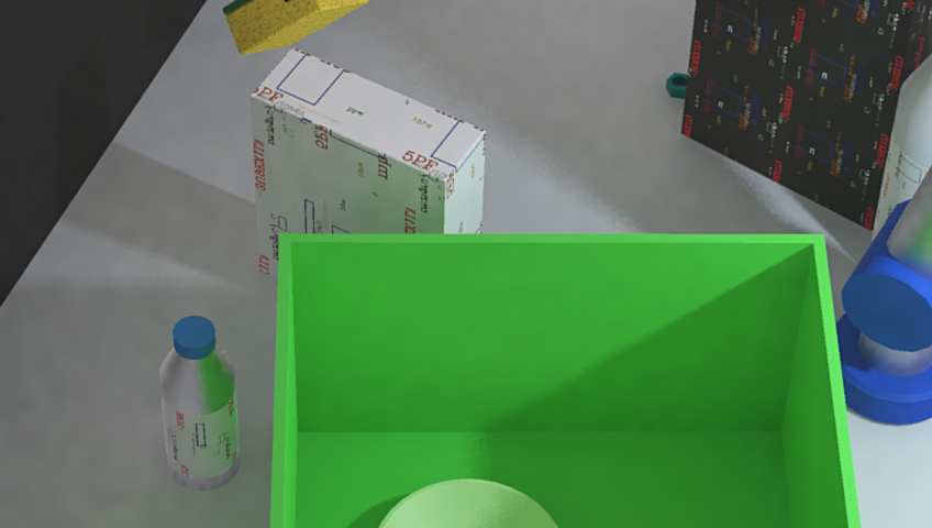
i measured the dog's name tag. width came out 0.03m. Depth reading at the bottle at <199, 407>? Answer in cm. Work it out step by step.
Actual size ≈ 5.3 cm
Edge pixels: (161, 405), (235, 400)
Size in the image = √((235 - 161)² + (405 - 400)²) = 74 px
Focal length ≈ 2950 px
Depth = focal length · actual size / size in the image = 2950 · 5.3 / 74 = 211.3 cm
